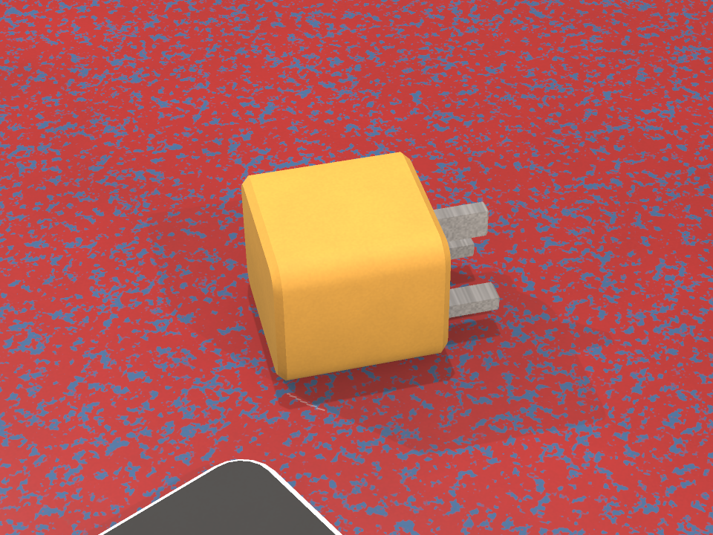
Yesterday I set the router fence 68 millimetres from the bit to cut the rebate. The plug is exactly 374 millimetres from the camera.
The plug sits 374 millimetres from the camera.
